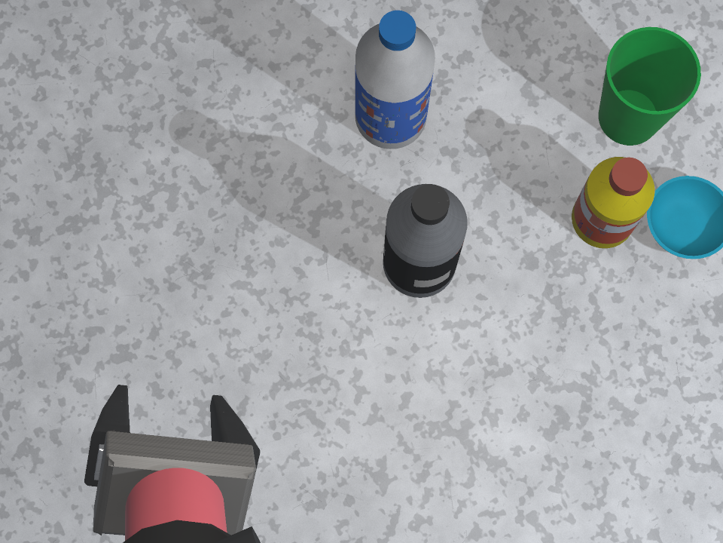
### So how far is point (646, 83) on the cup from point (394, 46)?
0.292 m

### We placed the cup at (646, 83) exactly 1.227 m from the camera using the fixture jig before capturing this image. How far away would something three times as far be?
3.681 m

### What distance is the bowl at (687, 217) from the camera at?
1.212 m

